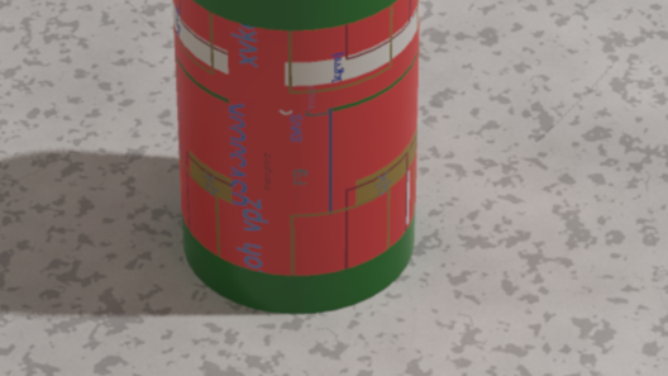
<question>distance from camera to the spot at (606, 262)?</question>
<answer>Approximately 887 millimetres.</answer>
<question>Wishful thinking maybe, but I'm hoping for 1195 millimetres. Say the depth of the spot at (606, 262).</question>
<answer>Looks like 887 millimetres.</answer>
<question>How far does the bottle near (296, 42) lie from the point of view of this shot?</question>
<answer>Roughly 807 millimetres.</answer>
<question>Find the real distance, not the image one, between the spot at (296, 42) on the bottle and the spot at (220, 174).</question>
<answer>I'd say 56 millimetres.</answer>
